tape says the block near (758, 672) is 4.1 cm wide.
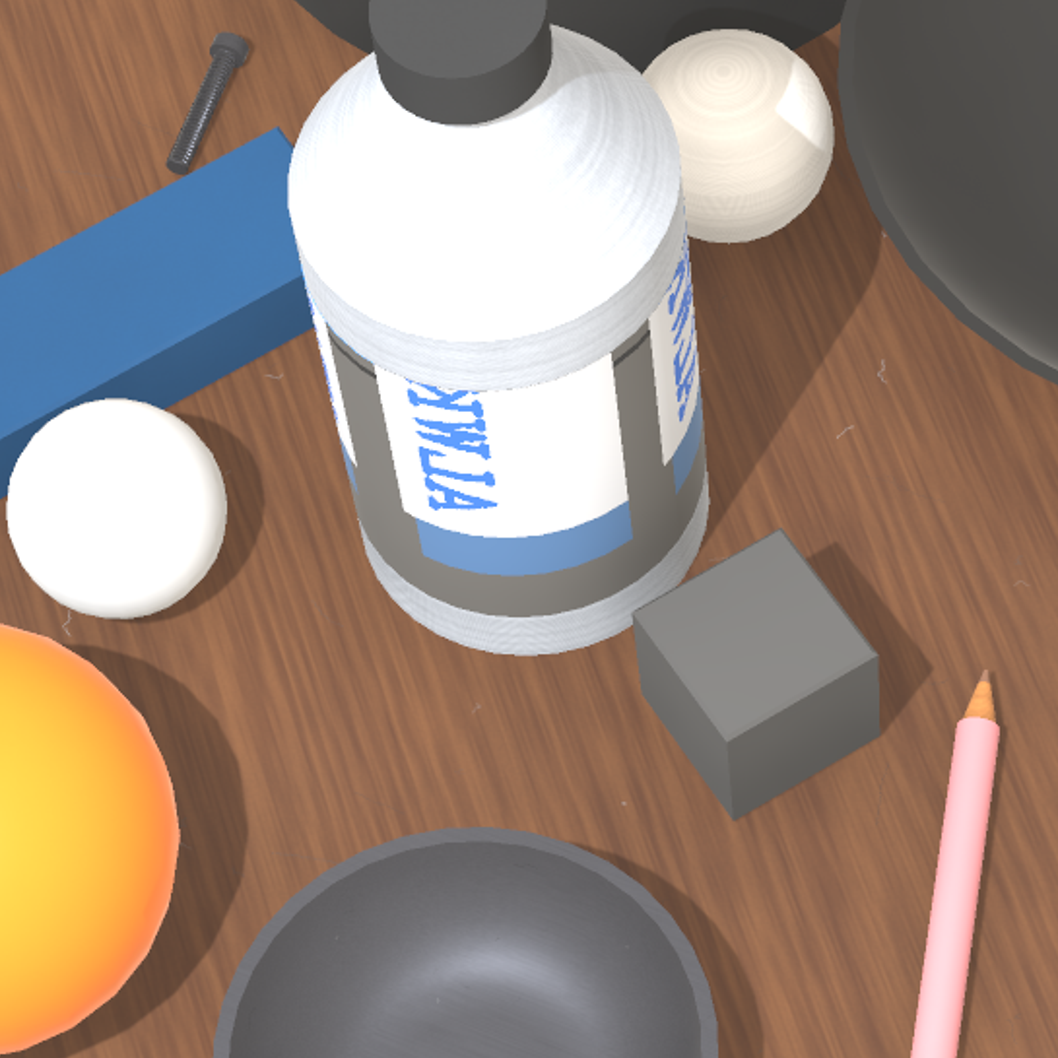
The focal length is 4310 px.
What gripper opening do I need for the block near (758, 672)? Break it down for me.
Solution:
True size = 4.1 cm (your figure)
No estimate is needed, so the answer is 4.1 cm.
